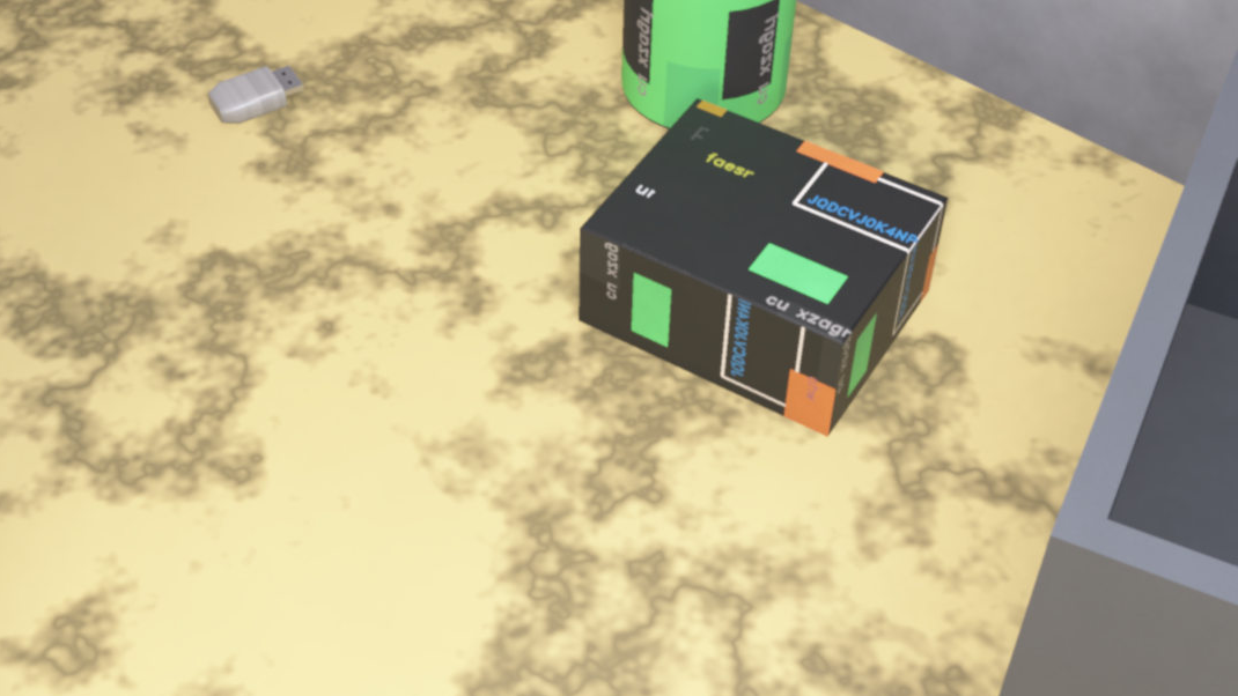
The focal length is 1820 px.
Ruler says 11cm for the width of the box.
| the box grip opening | 11cm |
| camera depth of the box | 60cm |
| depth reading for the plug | 73cm |
